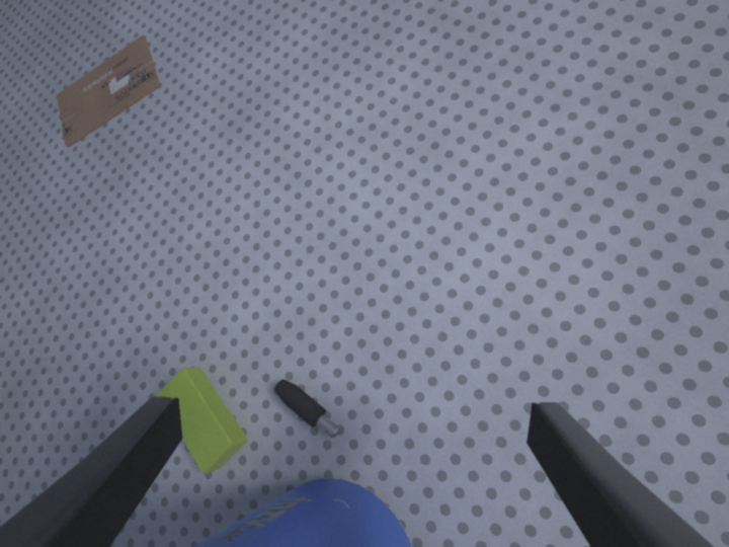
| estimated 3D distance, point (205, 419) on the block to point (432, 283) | 128 mm |
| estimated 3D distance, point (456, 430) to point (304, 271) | 106 mm |
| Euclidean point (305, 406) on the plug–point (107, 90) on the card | 273 mm |
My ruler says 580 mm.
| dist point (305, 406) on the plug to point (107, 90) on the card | 580 mm |
